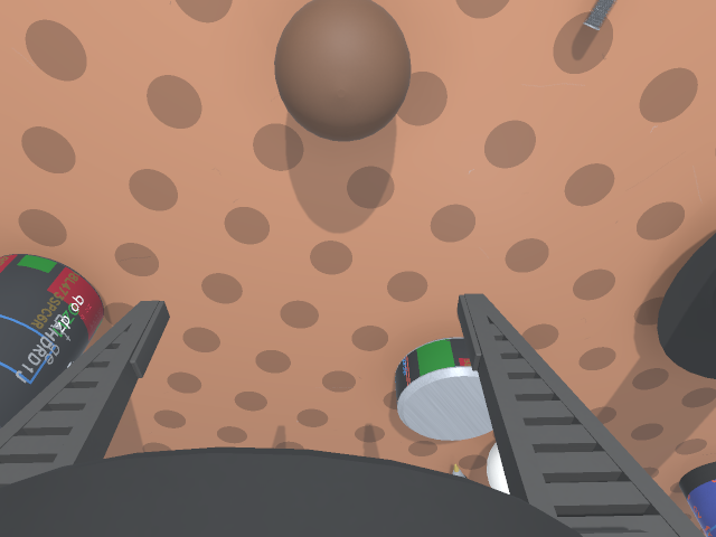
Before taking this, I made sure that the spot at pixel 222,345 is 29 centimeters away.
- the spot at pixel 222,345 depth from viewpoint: 29 centimeters
